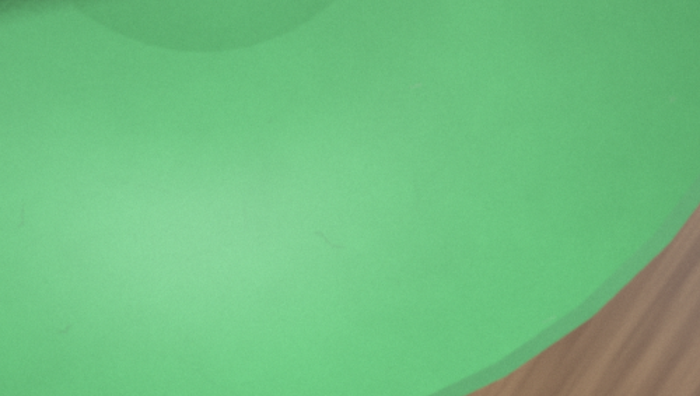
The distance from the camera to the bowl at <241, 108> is 22 cm.
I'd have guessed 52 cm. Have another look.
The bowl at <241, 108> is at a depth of 22 cm.
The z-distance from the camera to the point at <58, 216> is 21 cm.
